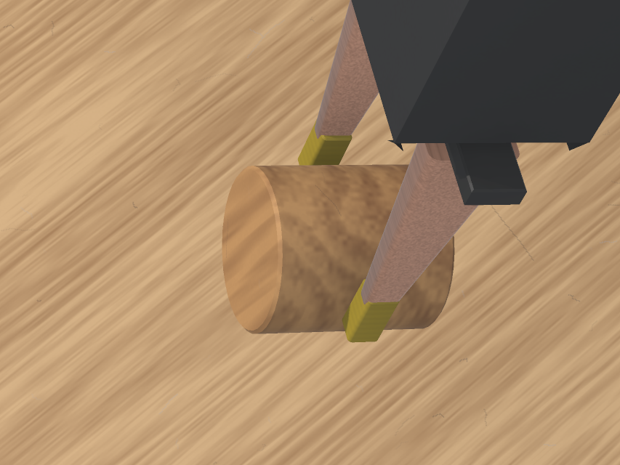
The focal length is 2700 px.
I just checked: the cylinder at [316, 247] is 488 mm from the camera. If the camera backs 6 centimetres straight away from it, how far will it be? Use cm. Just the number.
54.8

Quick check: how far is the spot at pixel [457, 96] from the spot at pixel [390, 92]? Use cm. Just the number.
1.3

